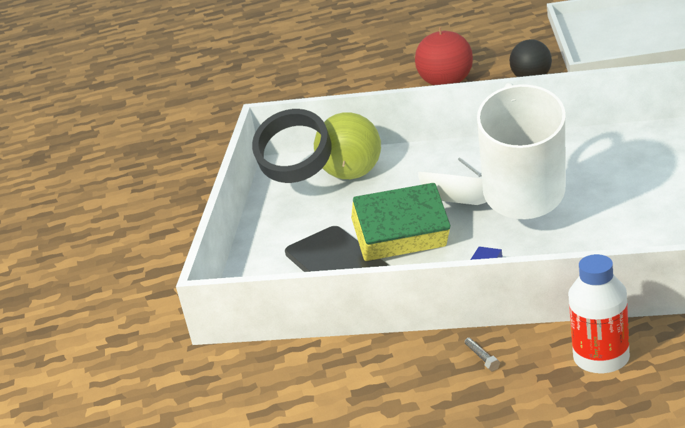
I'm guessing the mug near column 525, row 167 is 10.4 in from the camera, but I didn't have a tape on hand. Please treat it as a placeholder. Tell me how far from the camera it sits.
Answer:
48.3 in
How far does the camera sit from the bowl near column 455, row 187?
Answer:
52.5 in
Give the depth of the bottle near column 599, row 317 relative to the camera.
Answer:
42.7 in
